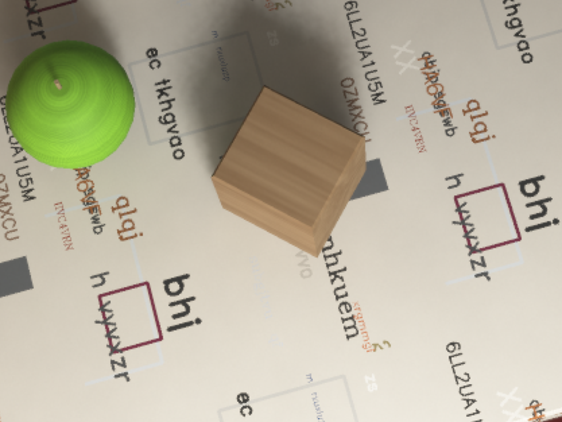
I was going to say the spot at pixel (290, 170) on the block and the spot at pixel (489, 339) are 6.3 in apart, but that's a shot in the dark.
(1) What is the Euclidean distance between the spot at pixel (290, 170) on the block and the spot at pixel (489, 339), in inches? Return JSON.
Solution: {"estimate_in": 5.9}
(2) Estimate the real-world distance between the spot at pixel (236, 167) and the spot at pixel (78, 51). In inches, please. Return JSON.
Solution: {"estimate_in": 4.5}
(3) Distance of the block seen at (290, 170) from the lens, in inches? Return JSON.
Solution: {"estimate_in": 34.9}
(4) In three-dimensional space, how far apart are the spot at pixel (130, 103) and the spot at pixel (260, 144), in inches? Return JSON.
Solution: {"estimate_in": 3.5}
